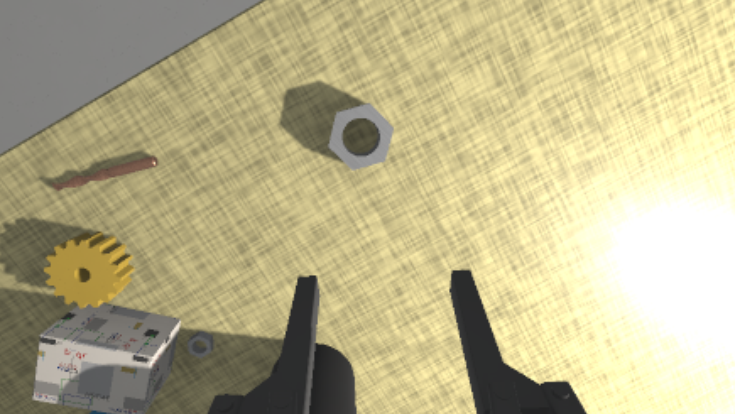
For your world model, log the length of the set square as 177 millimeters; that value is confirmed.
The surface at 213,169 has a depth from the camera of 310 millimeters.
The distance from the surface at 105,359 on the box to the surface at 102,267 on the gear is 59 millimeters.
